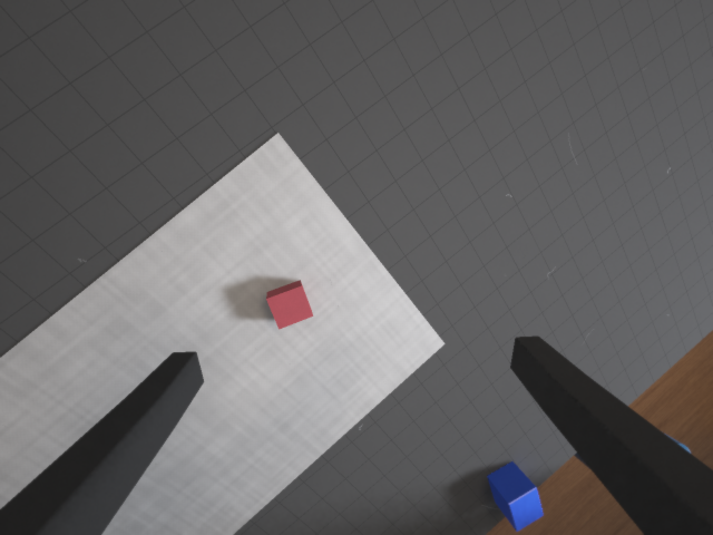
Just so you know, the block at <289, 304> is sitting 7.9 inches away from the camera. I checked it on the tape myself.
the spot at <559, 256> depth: 10.6 inches
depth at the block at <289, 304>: 7.9 inches
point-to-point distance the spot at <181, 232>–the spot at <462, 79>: 8.5 inches
